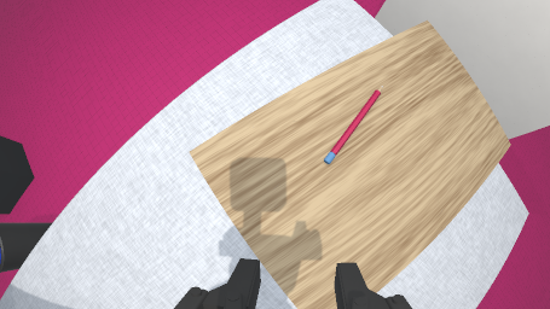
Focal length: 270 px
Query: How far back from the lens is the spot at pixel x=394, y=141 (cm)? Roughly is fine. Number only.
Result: 36
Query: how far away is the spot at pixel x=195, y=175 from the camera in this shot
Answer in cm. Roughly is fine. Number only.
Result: 33
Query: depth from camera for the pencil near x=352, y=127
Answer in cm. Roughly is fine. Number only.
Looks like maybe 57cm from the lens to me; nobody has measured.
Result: 35
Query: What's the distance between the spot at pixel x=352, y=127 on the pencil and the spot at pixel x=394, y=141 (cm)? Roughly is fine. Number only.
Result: 7
